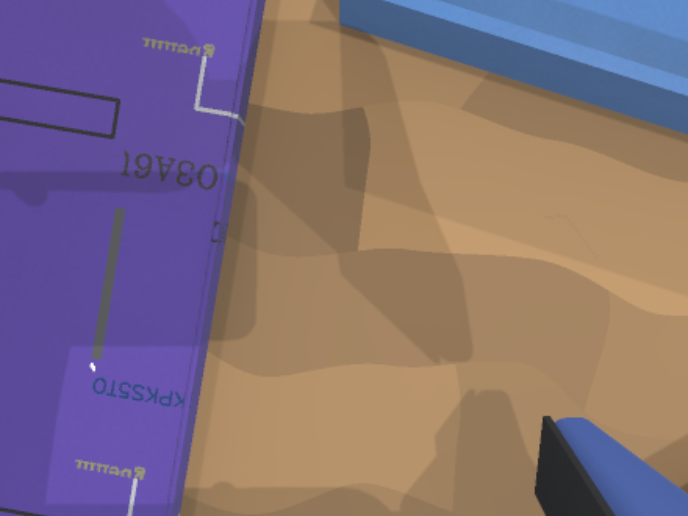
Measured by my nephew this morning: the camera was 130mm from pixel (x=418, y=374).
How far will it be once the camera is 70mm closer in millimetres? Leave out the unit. 60
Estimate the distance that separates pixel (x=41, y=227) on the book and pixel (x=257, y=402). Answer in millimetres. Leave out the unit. 53
